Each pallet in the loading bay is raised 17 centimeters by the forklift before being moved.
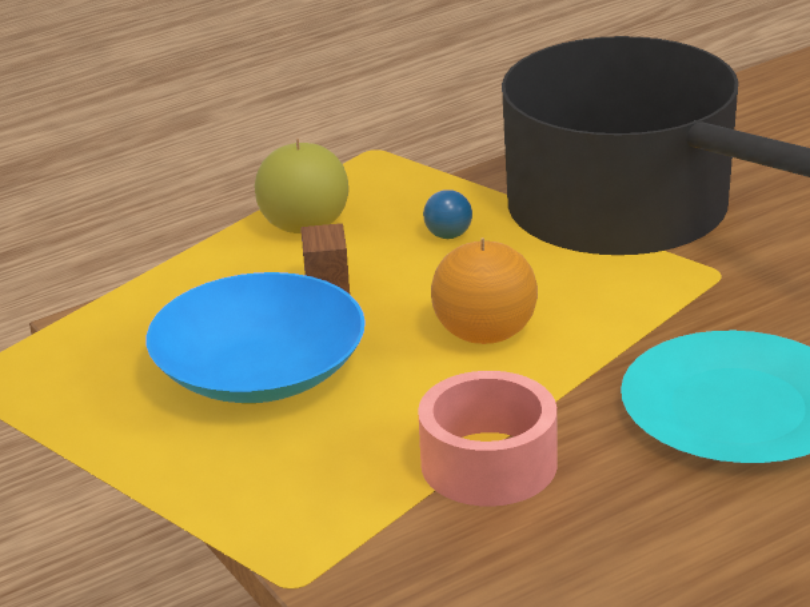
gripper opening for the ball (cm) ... 4
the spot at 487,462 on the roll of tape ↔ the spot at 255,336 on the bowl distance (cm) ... 29
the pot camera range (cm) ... 145
